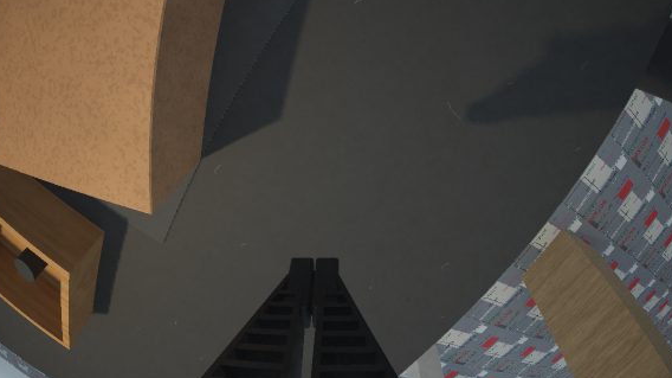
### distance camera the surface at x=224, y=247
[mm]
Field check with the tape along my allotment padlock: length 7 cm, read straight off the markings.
237 millimeters

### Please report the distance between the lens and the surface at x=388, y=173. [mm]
207 millimeters

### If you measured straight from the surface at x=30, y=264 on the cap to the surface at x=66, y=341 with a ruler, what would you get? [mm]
83 millimeters

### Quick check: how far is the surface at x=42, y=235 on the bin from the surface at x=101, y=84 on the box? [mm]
166 millimeters

